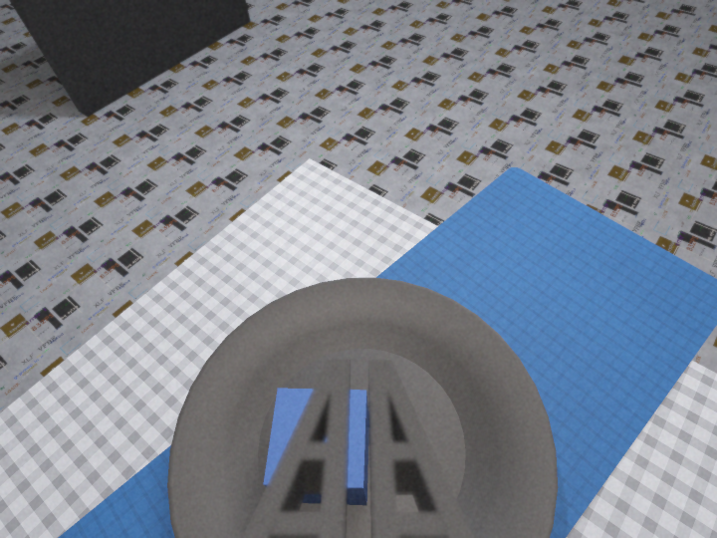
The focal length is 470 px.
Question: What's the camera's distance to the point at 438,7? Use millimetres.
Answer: 2180 millimetres

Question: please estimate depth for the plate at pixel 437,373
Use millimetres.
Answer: 327 millimetres

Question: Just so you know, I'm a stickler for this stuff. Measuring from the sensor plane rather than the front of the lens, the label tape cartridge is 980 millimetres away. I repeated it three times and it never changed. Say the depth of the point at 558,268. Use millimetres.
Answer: 380 millimetres

